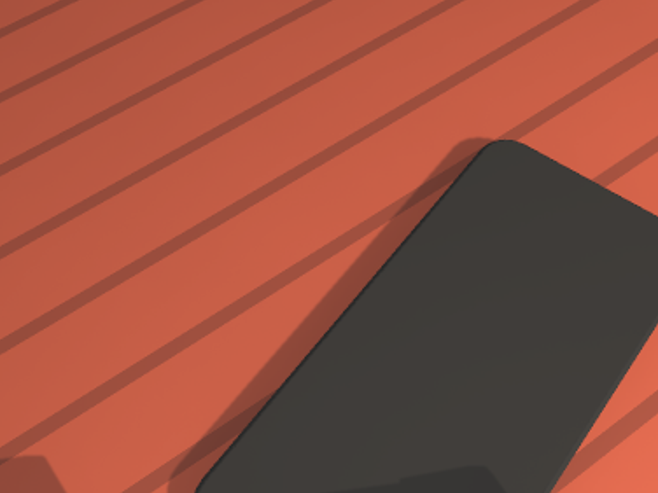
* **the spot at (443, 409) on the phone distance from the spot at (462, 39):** 6 inches
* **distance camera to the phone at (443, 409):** 7.1 inches
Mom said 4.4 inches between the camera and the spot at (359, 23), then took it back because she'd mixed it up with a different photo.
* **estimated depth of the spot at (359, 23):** 10.6 inches
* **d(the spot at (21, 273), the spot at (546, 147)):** 7.3 inches
